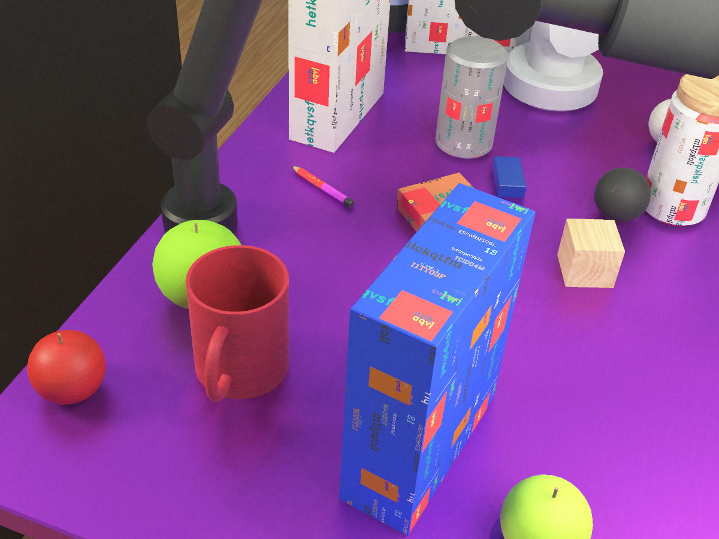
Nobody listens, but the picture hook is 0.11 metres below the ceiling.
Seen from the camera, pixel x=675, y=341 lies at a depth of 0.84 metres.
